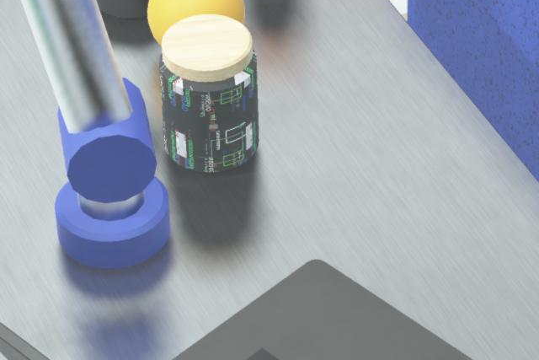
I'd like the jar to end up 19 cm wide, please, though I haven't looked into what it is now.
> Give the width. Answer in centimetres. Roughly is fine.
7
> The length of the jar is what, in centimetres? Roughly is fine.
12
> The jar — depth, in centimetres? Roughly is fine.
178
